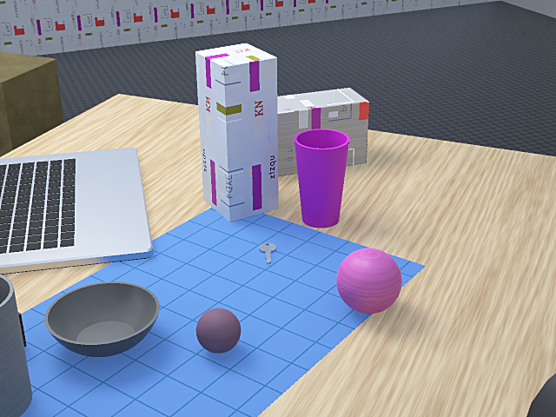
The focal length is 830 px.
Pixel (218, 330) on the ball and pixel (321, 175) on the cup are 283 millimetres apart.
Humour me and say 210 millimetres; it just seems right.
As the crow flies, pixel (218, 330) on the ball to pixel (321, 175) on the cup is 283 millimetres.
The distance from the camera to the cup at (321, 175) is 988 millimetres.
